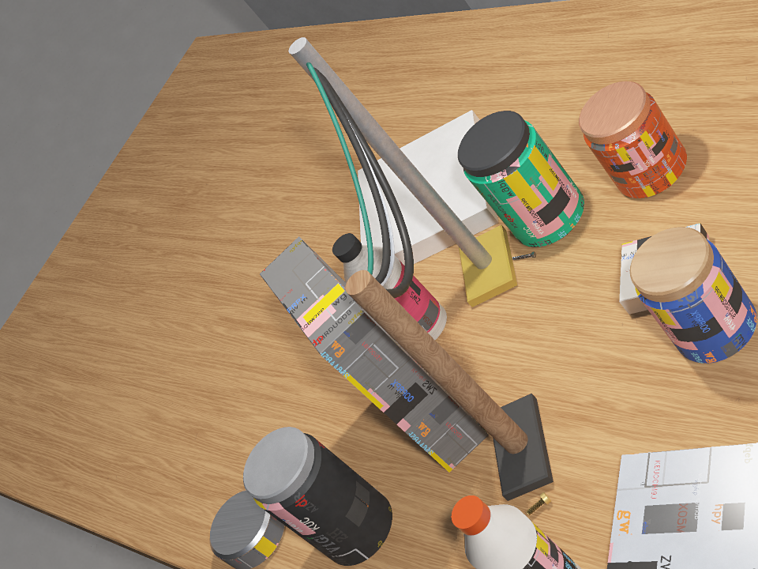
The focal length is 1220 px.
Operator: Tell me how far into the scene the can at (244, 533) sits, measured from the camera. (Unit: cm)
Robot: 132.1cm
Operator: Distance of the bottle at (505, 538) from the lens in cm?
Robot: 100.6cm
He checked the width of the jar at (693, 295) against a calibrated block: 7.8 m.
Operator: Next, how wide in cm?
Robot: 7.8 m can't be right. It looks like about 7.8cm.
